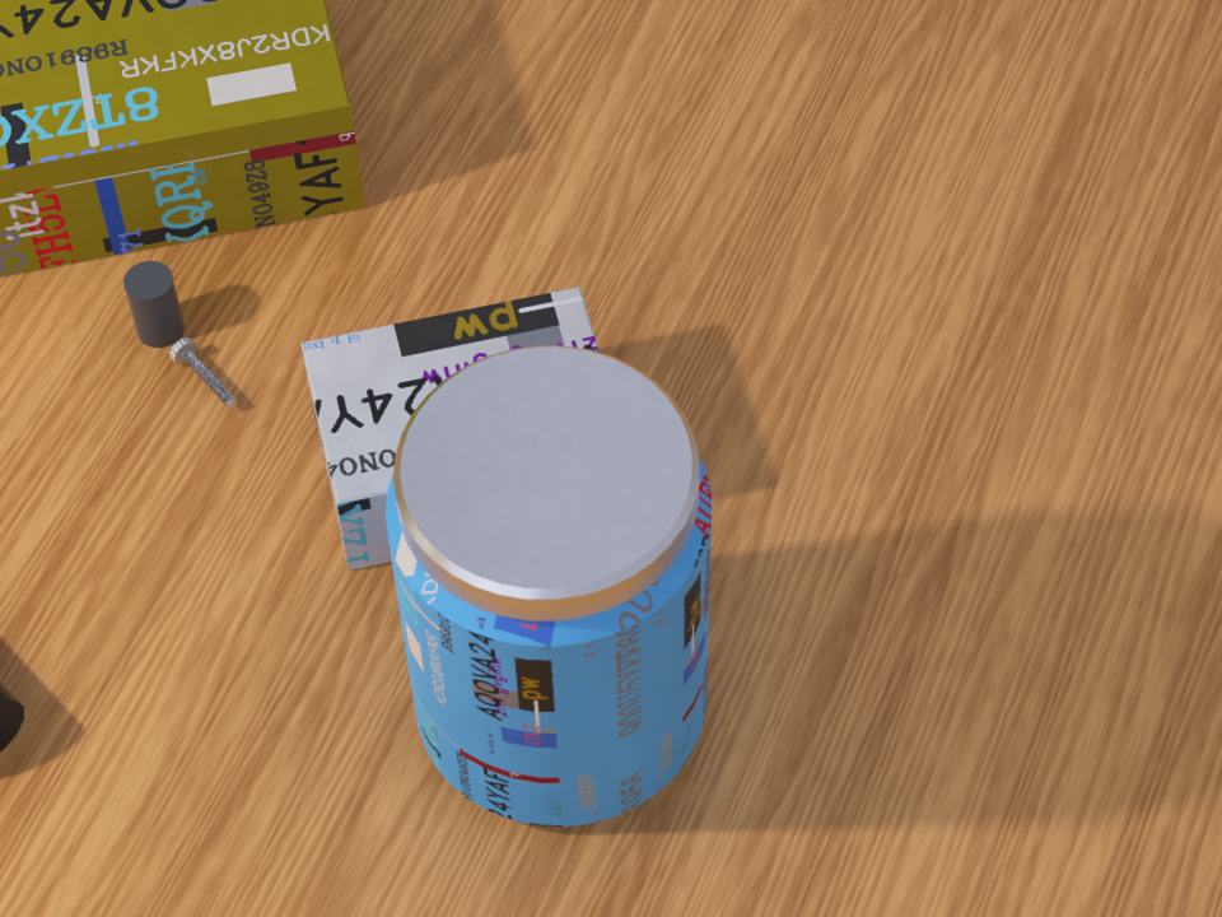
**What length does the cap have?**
31 mm

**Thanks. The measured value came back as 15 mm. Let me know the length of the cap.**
15 mm

